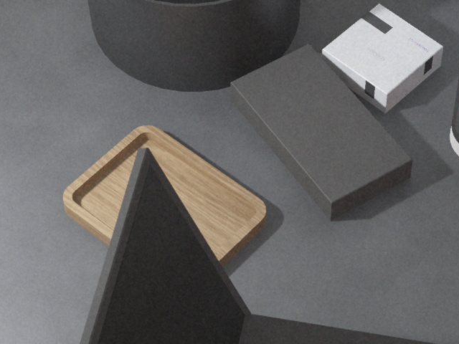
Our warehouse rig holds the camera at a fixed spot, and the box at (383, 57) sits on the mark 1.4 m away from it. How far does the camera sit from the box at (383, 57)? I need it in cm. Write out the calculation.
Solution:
Distance from the camera = 140.0 cm (your figure)
No estimate is needed, so the answer is 140.0 cm.
